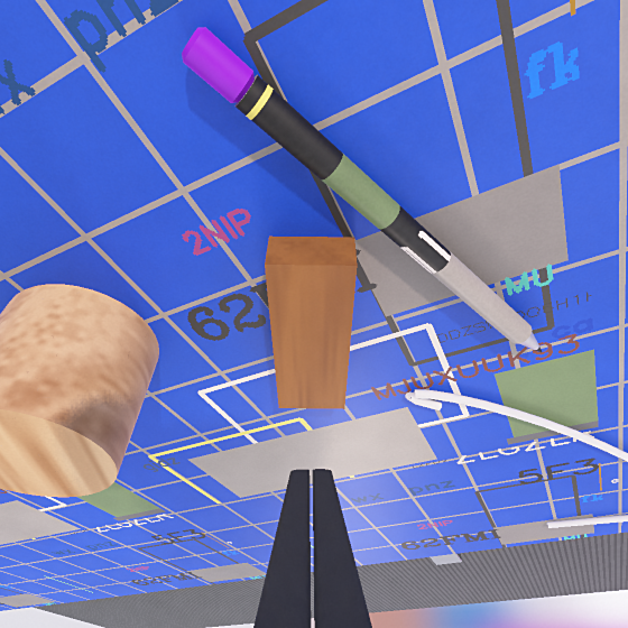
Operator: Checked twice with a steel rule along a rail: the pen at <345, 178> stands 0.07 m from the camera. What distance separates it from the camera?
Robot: 0.07 m
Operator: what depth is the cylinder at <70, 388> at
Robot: 0.079 m
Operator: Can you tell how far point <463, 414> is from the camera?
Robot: 0.125 m
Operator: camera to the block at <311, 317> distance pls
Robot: 0.087 m
